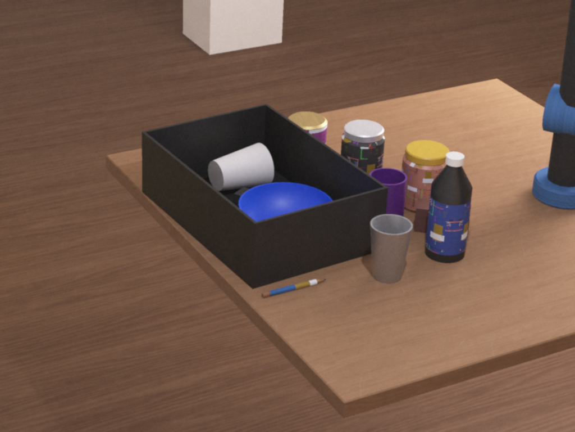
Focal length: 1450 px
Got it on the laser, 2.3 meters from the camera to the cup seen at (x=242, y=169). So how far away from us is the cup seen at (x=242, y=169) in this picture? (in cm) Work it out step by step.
Depth = 230.0 cm (as stated)
Answer: 230.0 cm
